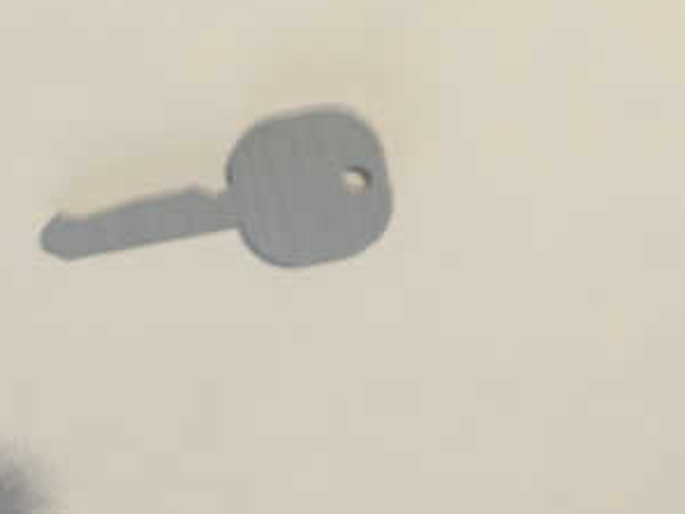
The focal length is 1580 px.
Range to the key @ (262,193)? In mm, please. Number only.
219
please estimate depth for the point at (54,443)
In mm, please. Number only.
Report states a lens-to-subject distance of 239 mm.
239
